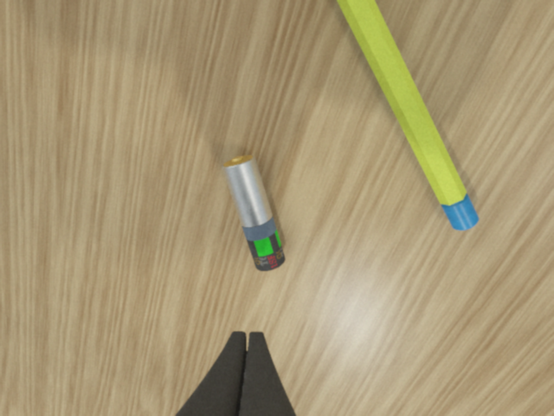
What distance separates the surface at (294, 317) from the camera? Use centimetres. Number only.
19.2
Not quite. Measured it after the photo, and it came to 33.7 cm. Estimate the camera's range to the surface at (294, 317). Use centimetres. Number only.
33.7
